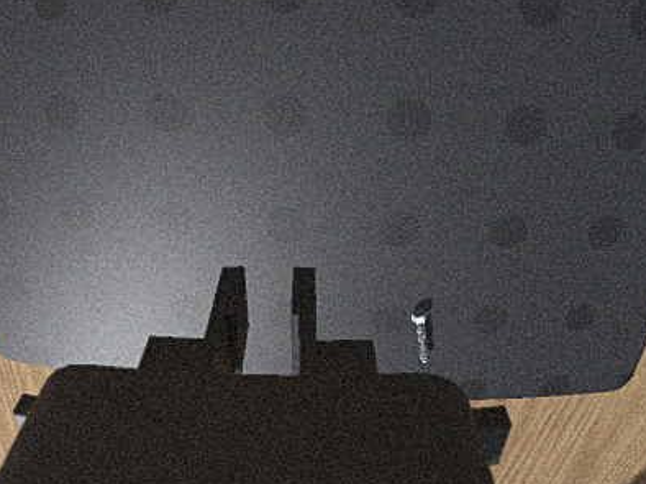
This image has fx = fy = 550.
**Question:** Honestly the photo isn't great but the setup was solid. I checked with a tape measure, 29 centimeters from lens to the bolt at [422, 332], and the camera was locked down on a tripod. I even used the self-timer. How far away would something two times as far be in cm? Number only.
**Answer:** 58

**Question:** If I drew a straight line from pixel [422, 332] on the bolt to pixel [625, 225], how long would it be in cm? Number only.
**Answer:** 12.3

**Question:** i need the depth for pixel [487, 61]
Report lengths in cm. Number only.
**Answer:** 22.2

